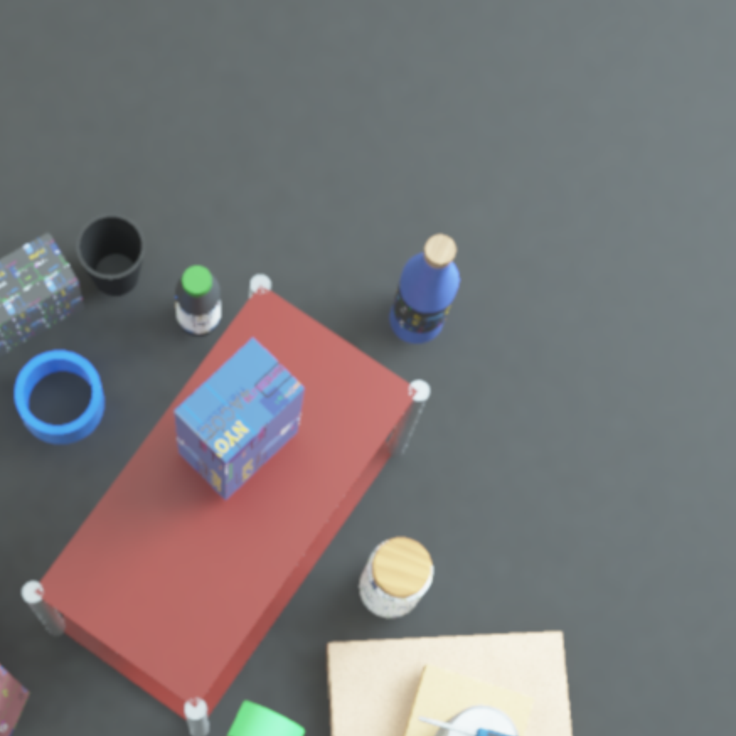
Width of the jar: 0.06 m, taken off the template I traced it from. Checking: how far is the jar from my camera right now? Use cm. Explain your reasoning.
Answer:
Physical size ≈ 6.0 cm (your figure)
Edge pixels: (367, 563), (423, 591)
Size in pixels = √((423 − 367)² + (591 − 563)²) = 63 px
Focal length ≈ 1780 px
Distance from the camera = focal length × physical size / size in pixels = 1780 × 6.0 / 63 = 169.5 cm
